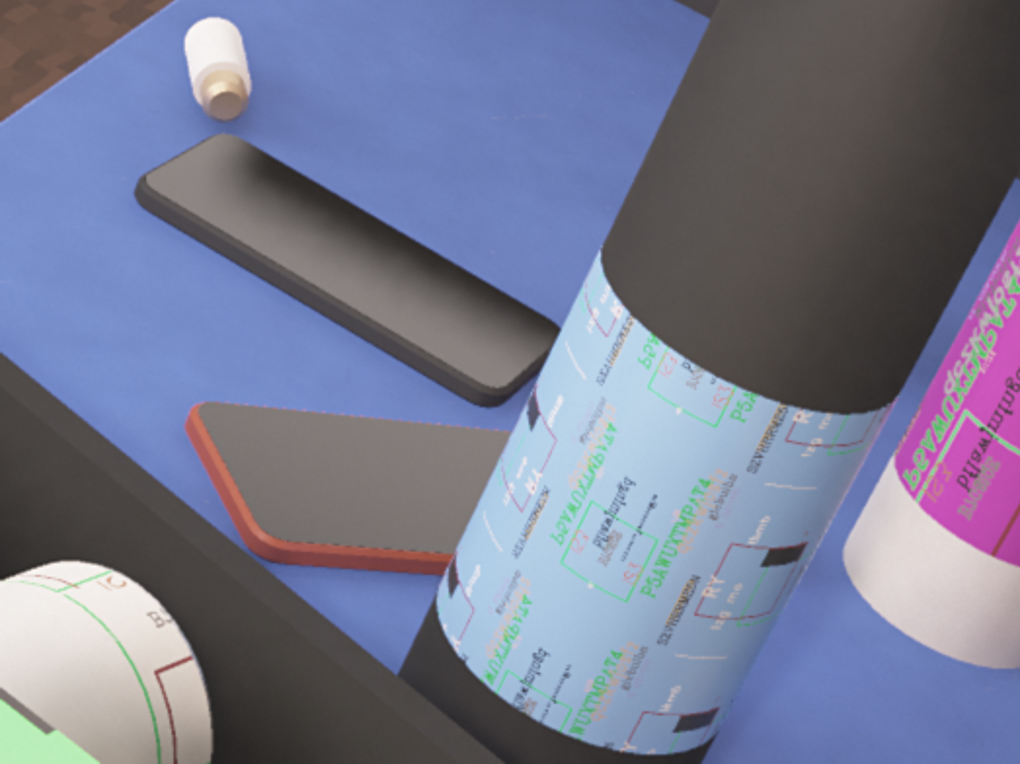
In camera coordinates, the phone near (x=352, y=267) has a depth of 113.7 cm.
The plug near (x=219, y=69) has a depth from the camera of 120.5 cm.
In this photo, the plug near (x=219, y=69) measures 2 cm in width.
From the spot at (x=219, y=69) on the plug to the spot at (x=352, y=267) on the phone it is 11.5 cm.
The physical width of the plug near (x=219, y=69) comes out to 2 cm.
